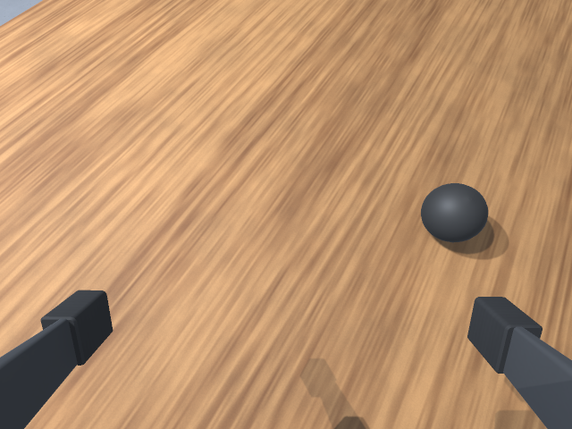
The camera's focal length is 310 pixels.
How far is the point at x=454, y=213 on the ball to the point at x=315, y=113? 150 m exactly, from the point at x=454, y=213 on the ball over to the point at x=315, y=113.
That 150 m doesn't fit this picture. I'd estimate 150 mm.
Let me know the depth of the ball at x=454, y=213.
It's 204 mm away.
